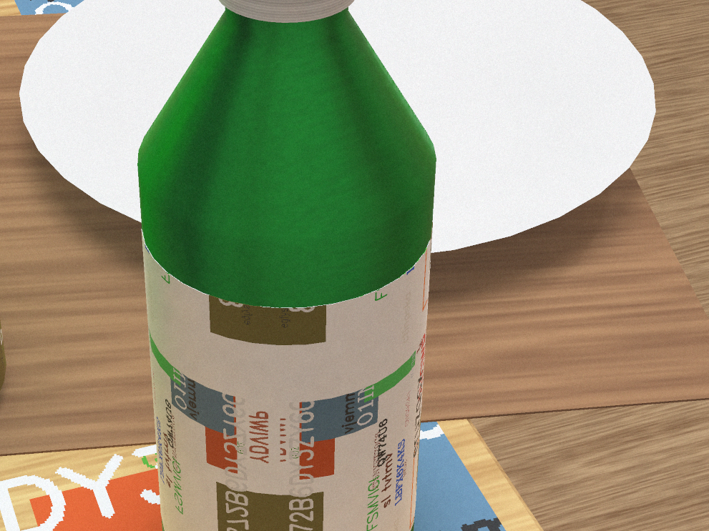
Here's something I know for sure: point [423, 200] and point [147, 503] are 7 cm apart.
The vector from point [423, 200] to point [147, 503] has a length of 7 cm.
